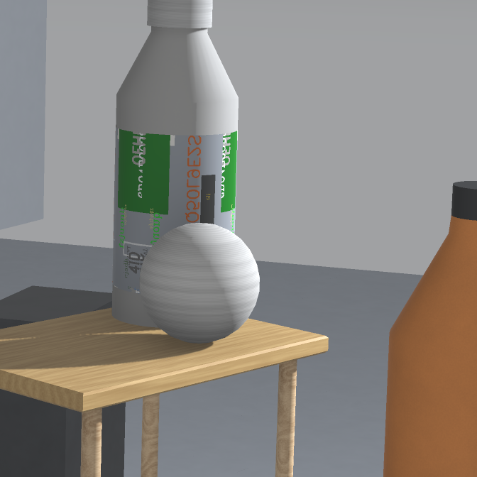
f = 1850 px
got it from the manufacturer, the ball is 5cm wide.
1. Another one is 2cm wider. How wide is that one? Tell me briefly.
It works out to 7cm.
